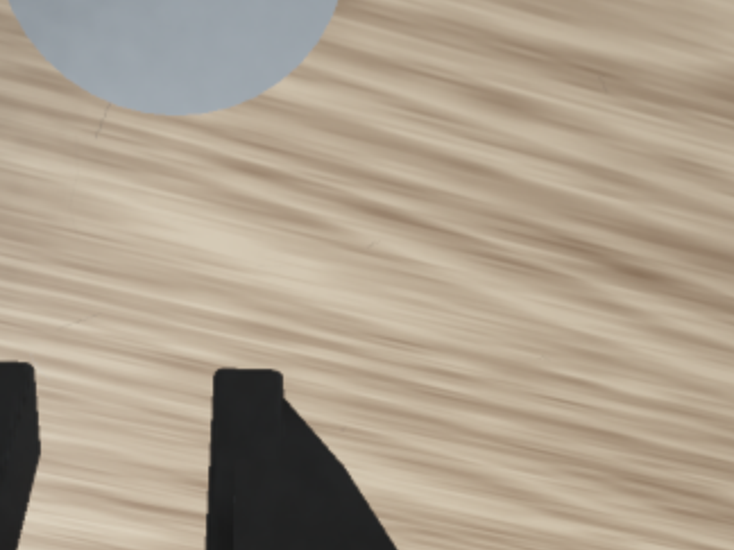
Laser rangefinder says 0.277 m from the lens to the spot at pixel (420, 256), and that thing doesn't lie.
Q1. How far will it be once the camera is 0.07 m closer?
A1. That would be 0.207 m.

